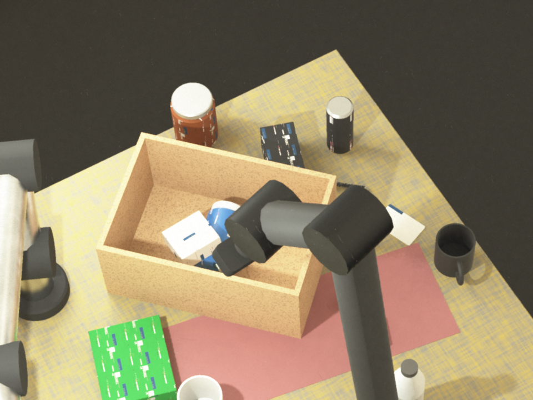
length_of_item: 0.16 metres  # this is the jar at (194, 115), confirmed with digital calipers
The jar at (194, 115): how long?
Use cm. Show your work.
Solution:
True size ~ 16.0 cm (your figure)
There's nothing to calculate: the length is 16.0 cm.
